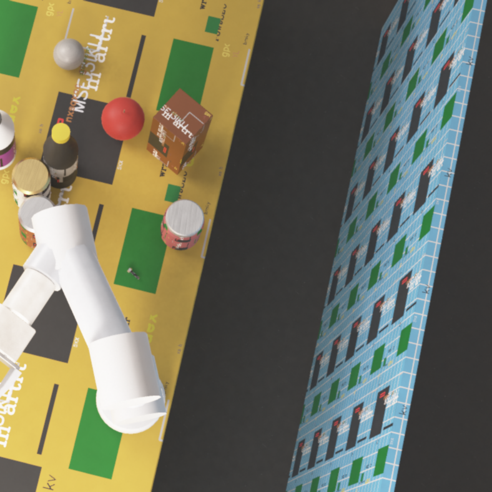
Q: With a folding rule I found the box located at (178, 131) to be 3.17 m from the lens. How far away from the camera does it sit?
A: 3.17 m
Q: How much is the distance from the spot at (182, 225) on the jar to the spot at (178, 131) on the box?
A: about 0.22 m
